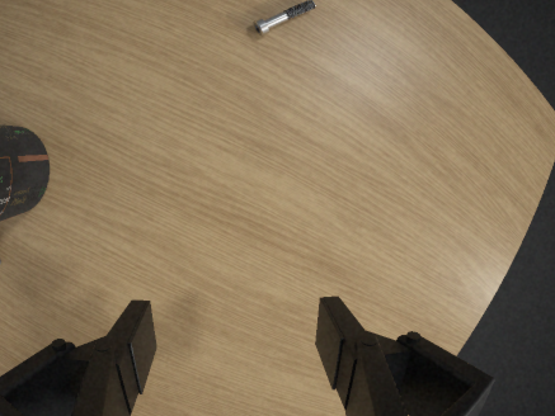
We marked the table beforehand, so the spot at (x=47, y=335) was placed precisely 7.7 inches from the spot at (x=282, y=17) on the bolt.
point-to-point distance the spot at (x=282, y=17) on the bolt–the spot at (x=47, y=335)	7.7 inches
